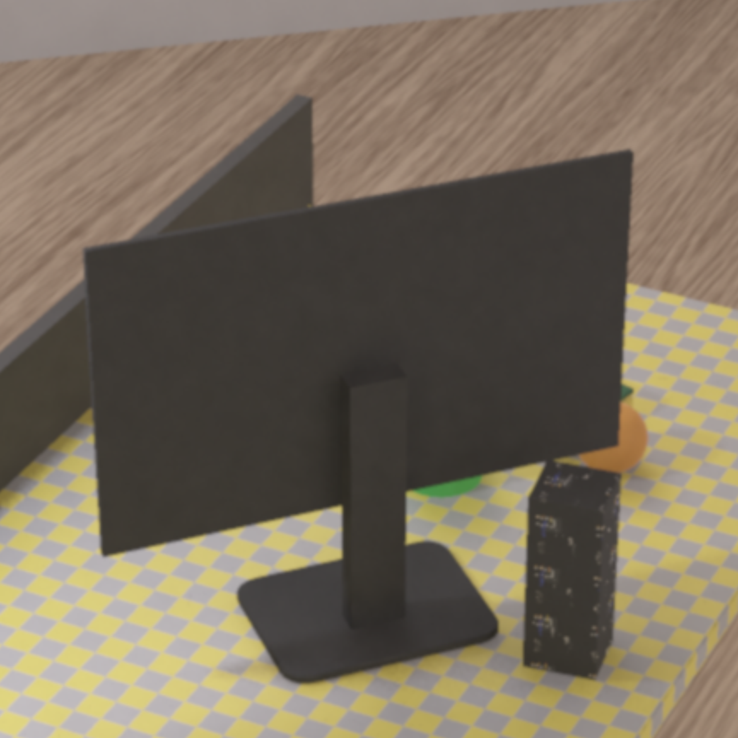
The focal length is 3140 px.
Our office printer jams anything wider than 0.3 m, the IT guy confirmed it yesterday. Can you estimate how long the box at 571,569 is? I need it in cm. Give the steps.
Distance: about 290.6 cm
Endpoints: (565, 674), (575, 466)
Size in pixels = sqrt((575 - 565)^2 + (674 - 466)^2) = 208 px
True size = distance * size in pixels / focal length = 290.6 * 208 / 3140 = 19.2 cm
